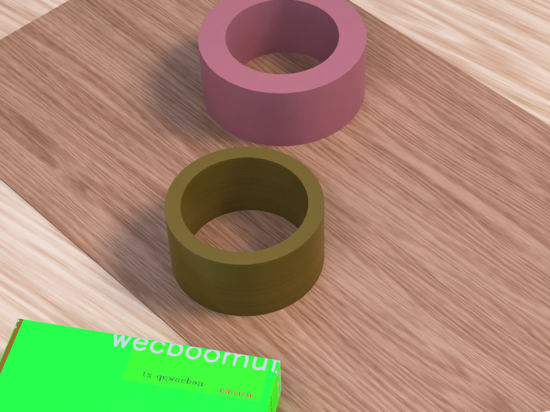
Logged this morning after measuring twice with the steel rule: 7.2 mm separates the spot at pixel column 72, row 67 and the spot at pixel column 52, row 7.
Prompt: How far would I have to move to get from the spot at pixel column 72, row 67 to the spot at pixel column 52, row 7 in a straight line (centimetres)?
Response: About 7.2cm, going by the photo. Is 7.2 mm a typo?

